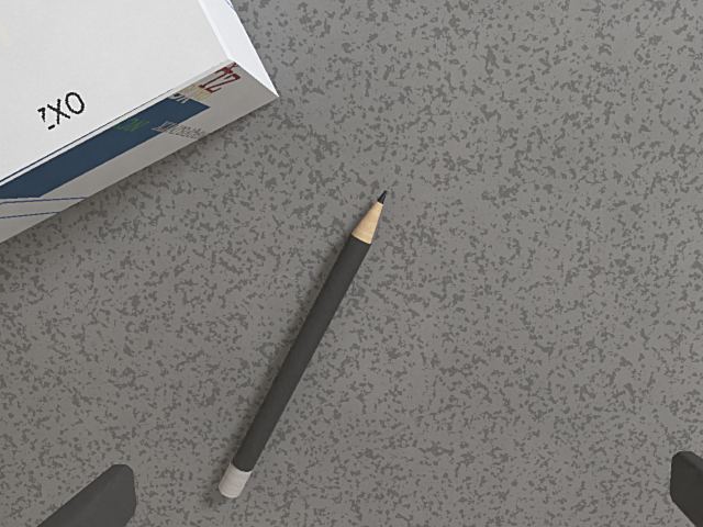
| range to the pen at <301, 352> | 17.3 cm |
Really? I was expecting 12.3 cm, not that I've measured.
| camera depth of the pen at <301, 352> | 17.3 cm |
